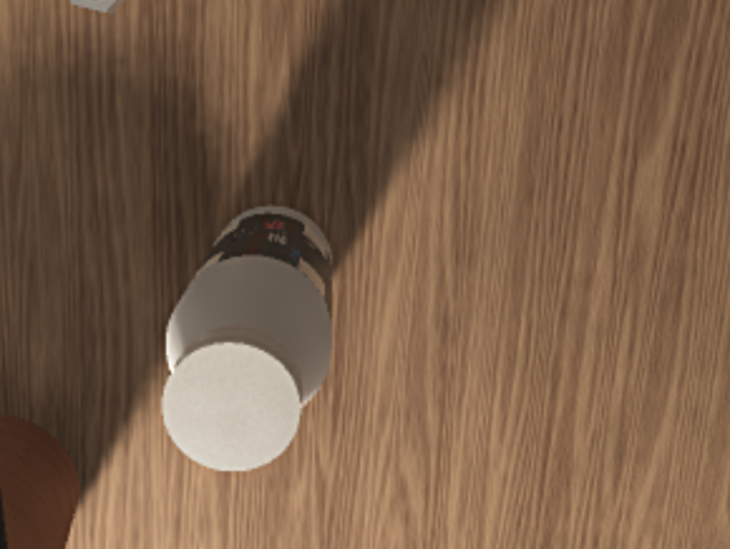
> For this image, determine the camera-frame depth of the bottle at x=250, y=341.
Relative to the camera, the bottle at x=250, y=341 sits at a depth of 184 mm.
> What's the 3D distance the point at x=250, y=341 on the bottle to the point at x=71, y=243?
The point at x=250, y=341 on the bottle and the point at x=71, y=243 are 147 mm apart.
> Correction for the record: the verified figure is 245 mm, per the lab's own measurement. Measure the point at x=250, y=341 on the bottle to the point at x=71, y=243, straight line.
Measured in 3D, the distance from the point at x=250, y=341 on the bottle to the point at x=71, y=243 is 245 mm.
